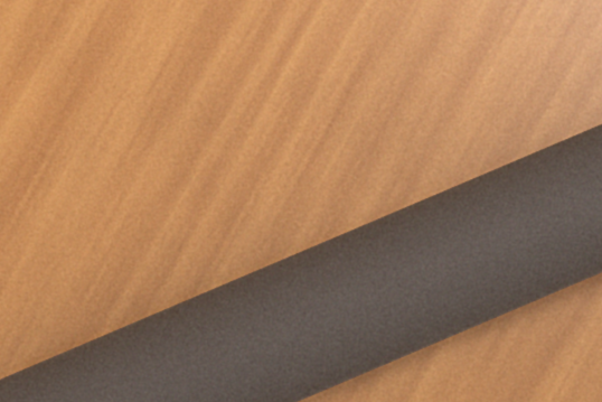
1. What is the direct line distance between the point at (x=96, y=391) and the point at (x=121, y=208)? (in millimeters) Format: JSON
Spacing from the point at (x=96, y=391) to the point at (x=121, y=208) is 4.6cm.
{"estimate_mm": 46}
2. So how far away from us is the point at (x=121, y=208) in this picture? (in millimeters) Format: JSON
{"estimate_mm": 422}
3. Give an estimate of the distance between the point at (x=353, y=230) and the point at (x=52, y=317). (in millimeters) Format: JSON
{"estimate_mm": 67}
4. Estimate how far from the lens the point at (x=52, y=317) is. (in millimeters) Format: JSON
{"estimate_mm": 421}
